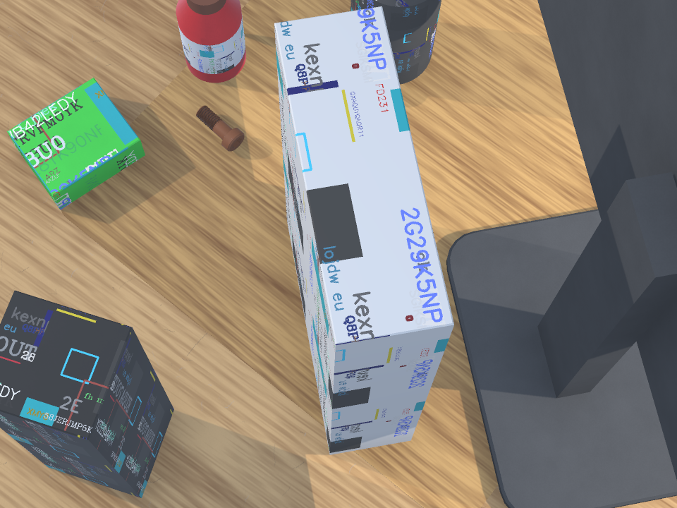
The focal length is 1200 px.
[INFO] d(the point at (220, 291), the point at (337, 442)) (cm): 15.6
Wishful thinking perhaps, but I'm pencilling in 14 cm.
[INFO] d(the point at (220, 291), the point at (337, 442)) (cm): 15.6
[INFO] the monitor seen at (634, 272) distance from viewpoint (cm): 64.8
